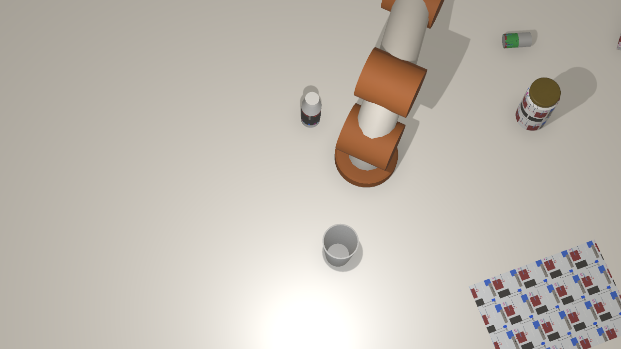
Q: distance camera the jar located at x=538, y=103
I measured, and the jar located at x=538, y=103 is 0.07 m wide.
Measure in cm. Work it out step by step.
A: True span = 7.0 cm (as stated)
Opposite edges: (524, 95), (552, 112)
Span in pixels = √((552 − 524)² + (112 − 95)²) = 33 px
Focal length ≈ 1150 px
Distance from the camera = focal length × true span / span in pixels = 1150 × 7.0 / 33 = 243.9 cm
